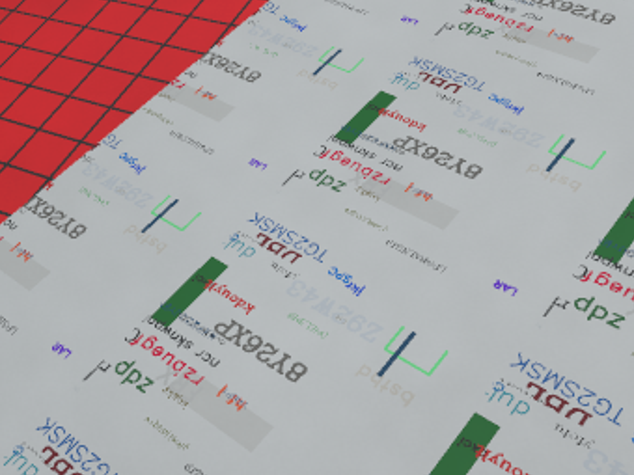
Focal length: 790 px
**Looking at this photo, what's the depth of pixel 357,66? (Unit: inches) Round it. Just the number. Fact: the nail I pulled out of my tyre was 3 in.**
9

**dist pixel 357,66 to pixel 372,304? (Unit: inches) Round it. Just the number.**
3

